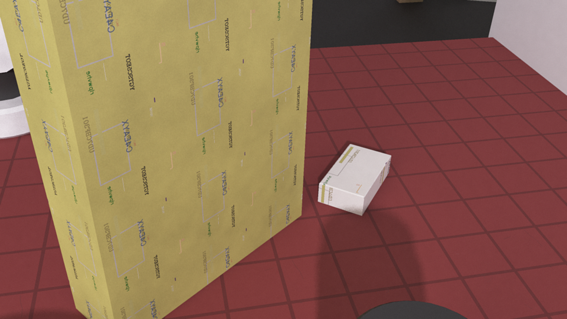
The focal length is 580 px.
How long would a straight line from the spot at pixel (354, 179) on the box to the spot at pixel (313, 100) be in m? Estimated: 0.197 m.
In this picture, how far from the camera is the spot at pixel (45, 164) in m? That's 0.354 m.
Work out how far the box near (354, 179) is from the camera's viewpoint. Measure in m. About 0.54 m from the camera.
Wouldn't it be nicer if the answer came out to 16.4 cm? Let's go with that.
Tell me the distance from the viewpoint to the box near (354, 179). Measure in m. Its depth is about 0.54 m.
